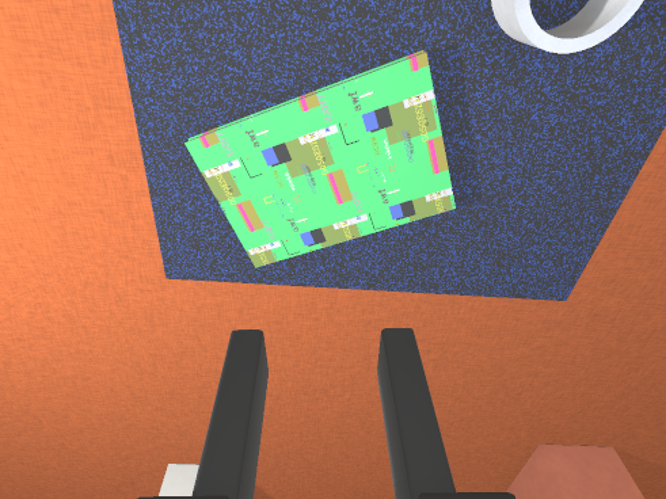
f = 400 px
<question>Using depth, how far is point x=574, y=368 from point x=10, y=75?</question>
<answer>2069 mm.</answer>
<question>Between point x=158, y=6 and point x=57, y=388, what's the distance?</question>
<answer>1817 mm.</answer>
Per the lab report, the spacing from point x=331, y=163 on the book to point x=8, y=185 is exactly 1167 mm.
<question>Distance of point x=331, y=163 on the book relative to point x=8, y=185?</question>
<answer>1167 mm.</answer>
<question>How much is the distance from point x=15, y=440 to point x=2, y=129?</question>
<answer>1593 mm.</answer>
